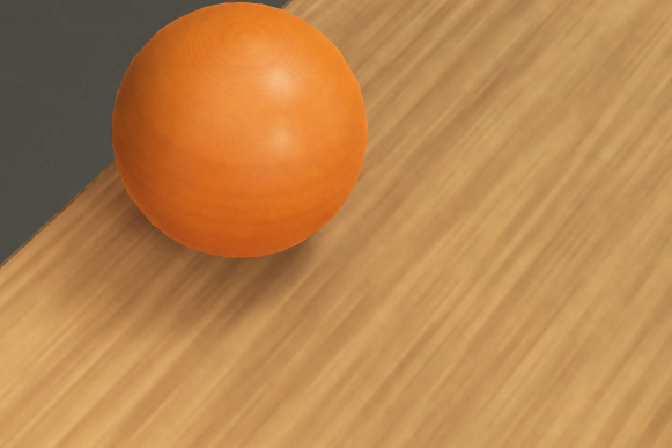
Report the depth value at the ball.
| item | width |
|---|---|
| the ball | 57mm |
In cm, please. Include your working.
Real span ≈ 5.7 cm (your figure)
Edges: (112, 130), (366, 130)
Span in the image = 366 - 112 = 254 px
Focal length ≈ 1660 px
Depth = focal length × real span / span in the image = 1660 × 5.7 / 254 = 37.3 cm
